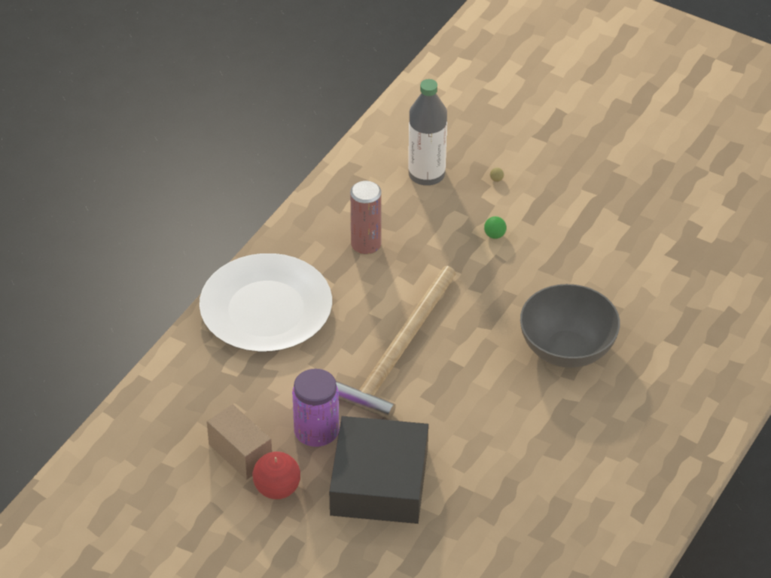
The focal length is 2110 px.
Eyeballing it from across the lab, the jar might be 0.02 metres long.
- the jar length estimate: 0.13 metres
